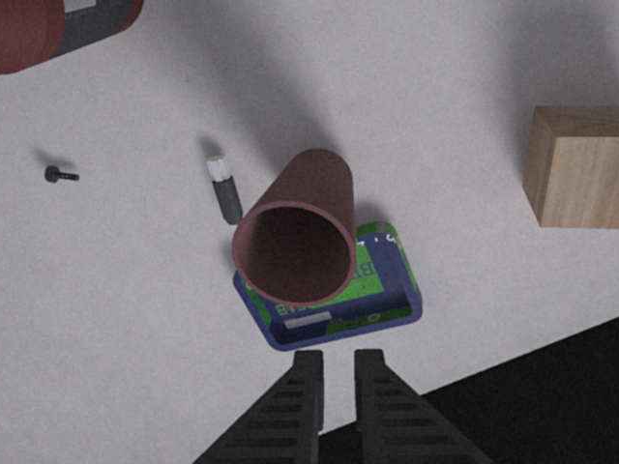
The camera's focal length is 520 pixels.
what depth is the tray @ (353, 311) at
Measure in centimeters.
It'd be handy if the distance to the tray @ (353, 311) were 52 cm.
40cm
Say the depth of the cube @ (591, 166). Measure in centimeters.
26.1cm
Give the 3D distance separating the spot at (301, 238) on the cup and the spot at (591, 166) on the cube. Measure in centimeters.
17.1cm
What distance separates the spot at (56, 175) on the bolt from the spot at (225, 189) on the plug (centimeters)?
12.4cm
